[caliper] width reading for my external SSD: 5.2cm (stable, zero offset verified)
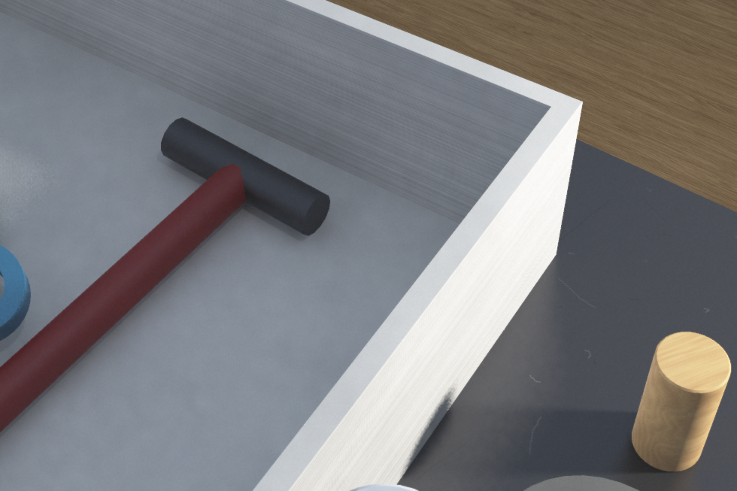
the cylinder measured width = 3.3cm
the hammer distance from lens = 66.7cm
